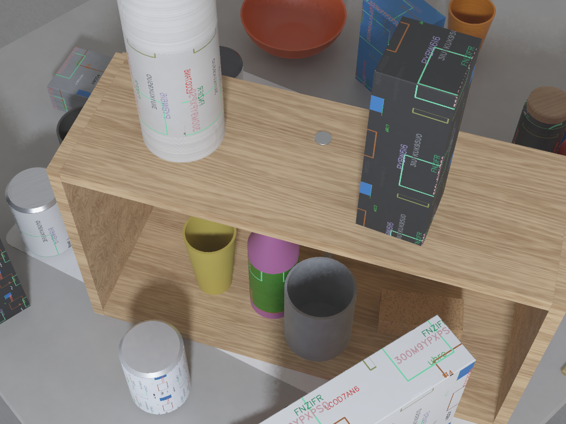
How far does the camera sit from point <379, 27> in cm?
128.7 cm
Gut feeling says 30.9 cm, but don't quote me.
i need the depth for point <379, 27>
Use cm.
128.7 cm
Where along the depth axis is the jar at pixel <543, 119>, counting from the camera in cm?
119.7 cm
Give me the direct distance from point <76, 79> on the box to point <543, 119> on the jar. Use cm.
67.4 cm
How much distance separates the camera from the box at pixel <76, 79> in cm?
134.5 cm
